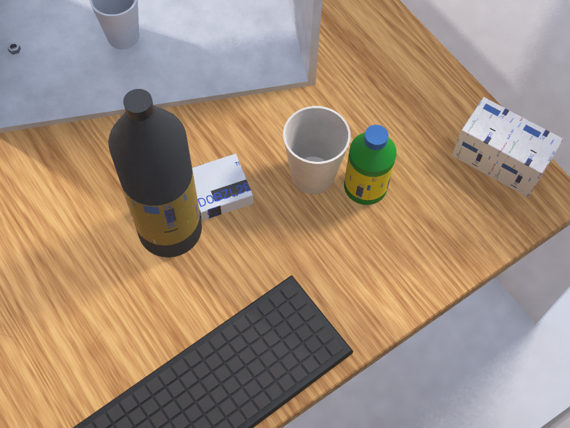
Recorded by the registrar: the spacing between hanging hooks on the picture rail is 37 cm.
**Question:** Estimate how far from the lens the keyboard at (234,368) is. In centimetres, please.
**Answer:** 104.6 cm

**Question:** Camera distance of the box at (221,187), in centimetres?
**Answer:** 114.8 cm

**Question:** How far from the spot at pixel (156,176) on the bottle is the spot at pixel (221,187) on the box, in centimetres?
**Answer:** 22.5 cm

